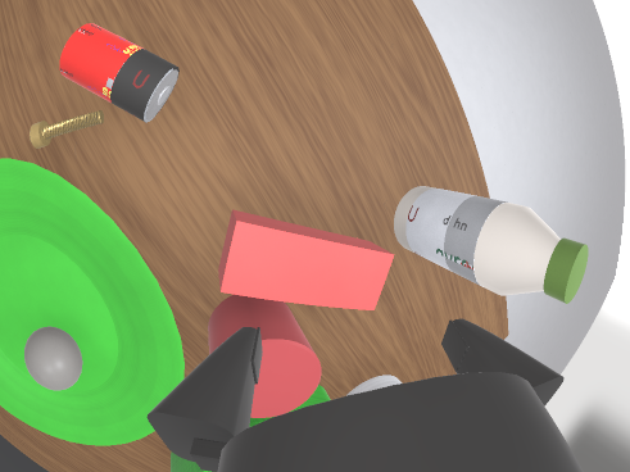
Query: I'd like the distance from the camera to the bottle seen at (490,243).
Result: 5 inches.
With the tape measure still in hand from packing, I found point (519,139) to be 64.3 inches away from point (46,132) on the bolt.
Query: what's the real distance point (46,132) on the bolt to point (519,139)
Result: I'll go with the given 64.3 inches.
